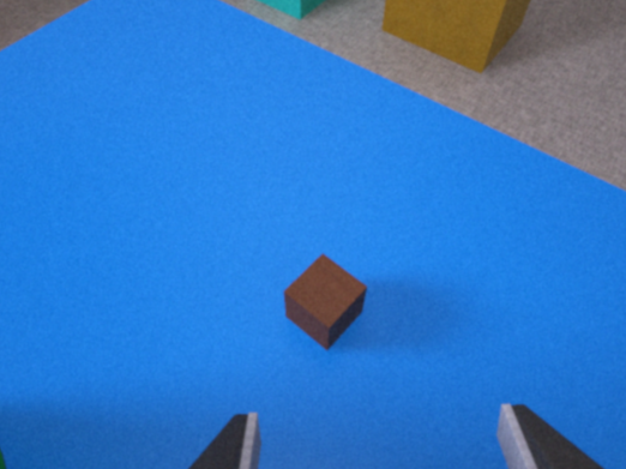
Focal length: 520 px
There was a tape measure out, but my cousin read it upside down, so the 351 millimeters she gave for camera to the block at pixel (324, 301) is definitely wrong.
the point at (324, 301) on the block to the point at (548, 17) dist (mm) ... 1809
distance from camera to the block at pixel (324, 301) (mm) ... 170
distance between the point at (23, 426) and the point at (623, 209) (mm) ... 239
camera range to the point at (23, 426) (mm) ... 167
